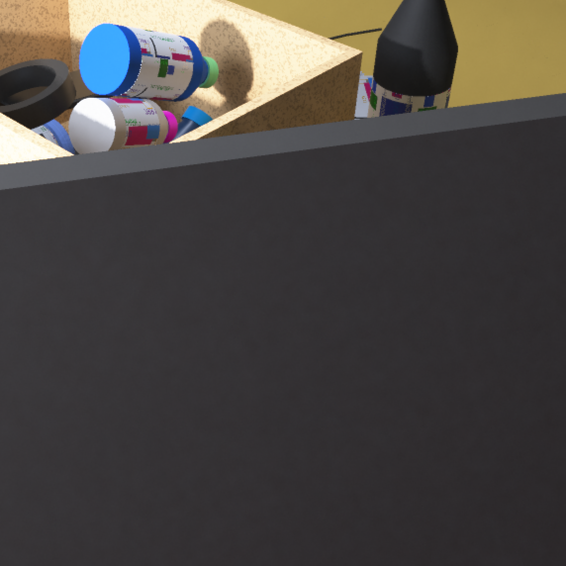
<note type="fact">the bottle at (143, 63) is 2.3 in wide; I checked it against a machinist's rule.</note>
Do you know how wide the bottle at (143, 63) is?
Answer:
2.3 in
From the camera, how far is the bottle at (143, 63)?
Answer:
32.6 in
